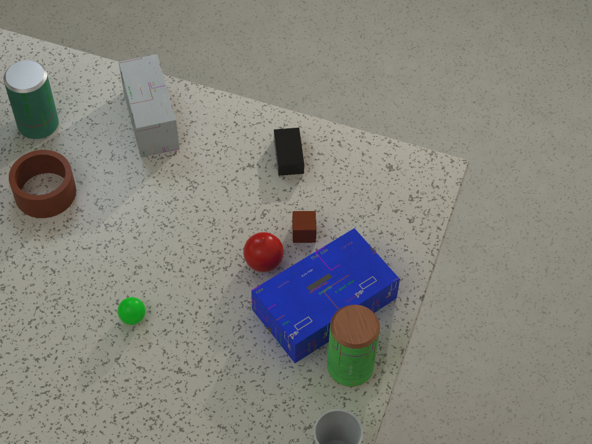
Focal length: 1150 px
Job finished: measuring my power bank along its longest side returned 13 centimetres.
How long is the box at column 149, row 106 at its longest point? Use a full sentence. The true length of the box at column 149, row 106, not its pixel size, is 16 centimetres.
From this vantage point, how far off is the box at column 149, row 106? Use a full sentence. The box at column 149, row 106 has a depth from the camera of 179 centimetres.
